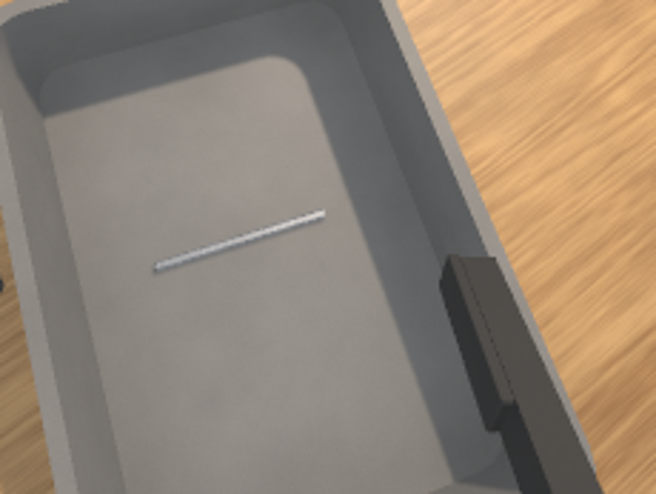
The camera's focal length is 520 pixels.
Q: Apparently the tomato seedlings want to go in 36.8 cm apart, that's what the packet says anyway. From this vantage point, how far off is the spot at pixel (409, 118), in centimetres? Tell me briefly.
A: 19.7 cm from the camera.
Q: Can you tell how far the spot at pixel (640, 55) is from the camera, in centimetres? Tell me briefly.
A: 25.2 cm.
